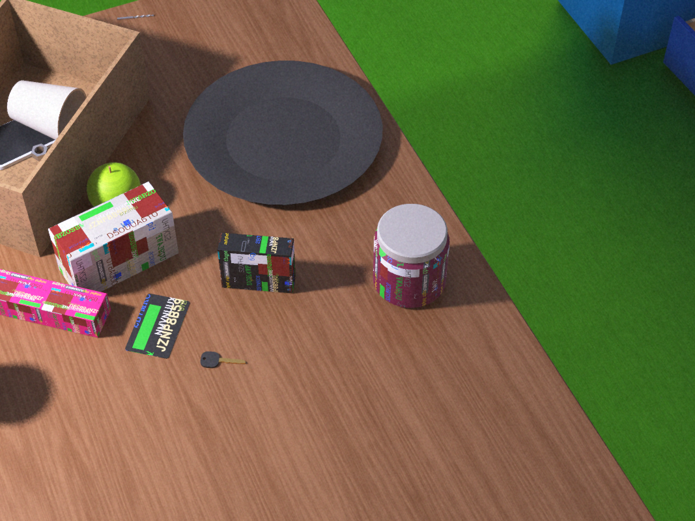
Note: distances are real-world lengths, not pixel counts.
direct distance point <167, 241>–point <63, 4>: 1.53 m
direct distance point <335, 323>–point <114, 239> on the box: 0.28 m
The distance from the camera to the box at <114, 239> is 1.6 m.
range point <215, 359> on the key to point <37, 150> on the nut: 0.42 m
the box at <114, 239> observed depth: 1.6 m
